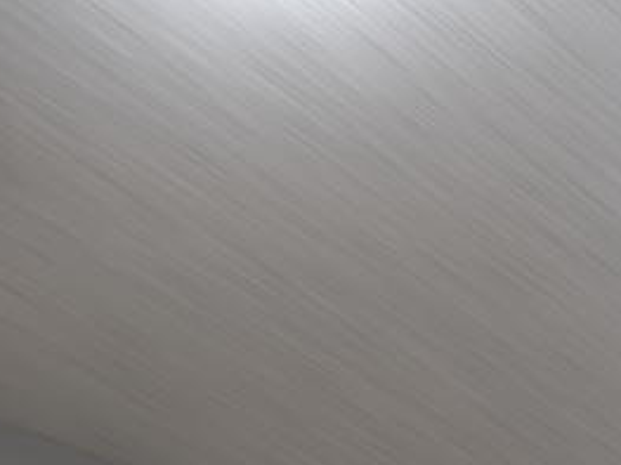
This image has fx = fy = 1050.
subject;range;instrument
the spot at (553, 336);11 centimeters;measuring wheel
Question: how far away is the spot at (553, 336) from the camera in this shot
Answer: 11 centimeters

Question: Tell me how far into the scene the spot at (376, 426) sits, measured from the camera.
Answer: 11.8 centimeters

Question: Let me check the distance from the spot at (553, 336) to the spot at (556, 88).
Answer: 2.9 centimeters

